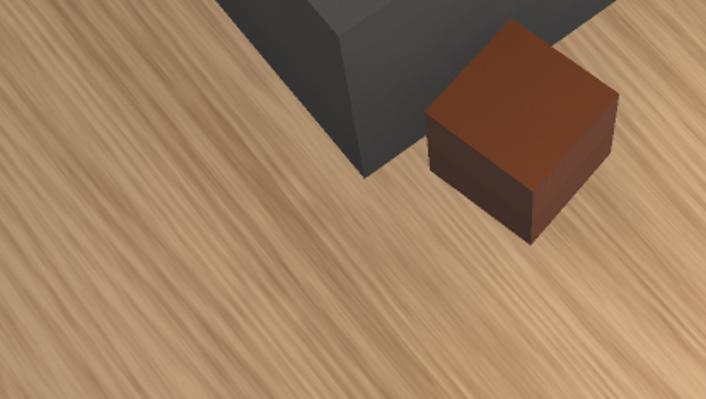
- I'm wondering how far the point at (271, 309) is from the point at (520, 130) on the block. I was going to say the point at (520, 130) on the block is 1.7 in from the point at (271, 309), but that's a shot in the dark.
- 3.1 in.
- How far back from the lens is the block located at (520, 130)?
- 14.9 in.
